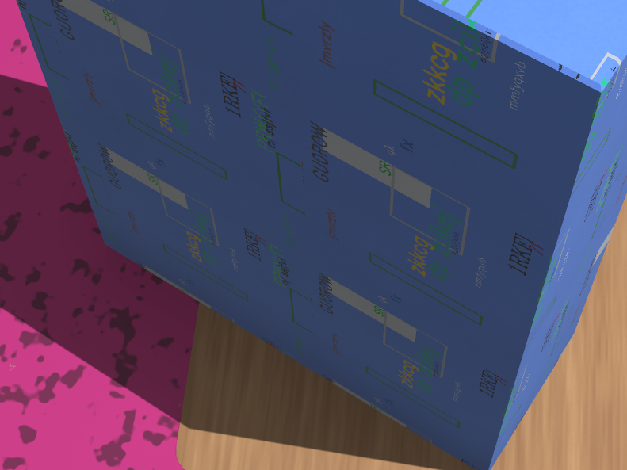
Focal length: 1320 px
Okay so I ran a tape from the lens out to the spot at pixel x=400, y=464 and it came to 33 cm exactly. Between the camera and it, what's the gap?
33 cm

